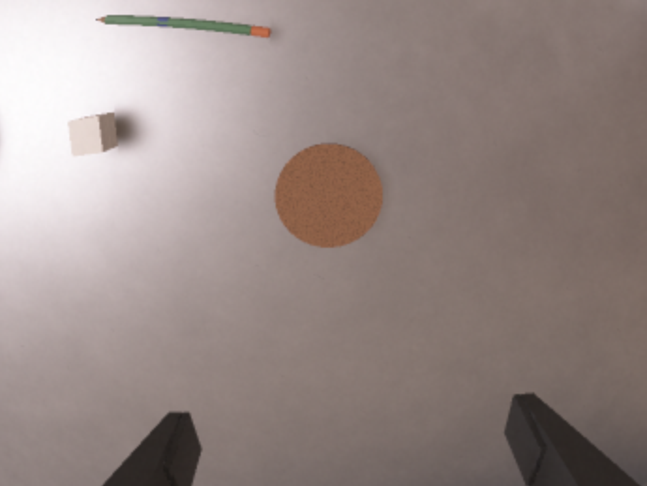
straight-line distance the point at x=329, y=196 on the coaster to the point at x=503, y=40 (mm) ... 190
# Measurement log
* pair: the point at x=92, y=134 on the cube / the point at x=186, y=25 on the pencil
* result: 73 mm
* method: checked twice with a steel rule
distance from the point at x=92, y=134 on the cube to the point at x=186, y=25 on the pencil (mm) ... 73
